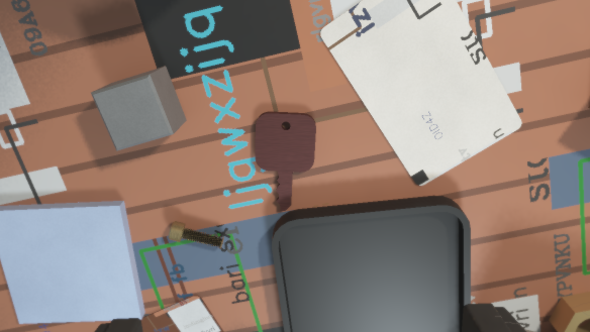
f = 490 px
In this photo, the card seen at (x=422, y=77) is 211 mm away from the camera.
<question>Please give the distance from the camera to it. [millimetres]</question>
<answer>211</answer>
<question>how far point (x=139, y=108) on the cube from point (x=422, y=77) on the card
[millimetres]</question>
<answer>120</answer>
